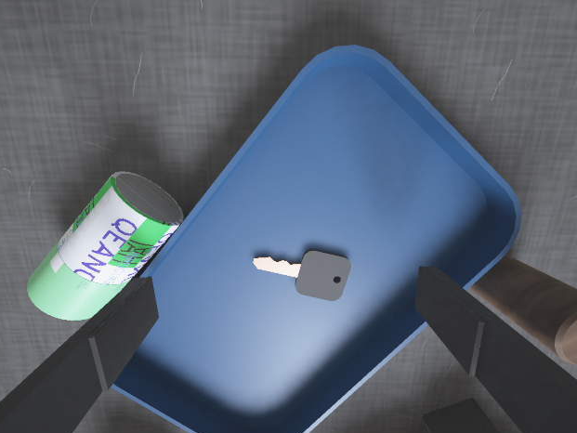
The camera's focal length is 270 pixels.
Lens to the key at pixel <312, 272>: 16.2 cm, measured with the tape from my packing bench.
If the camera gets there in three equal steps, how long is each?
5.4 cm.
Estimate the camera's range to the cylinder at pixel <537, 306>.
12.7 cm.
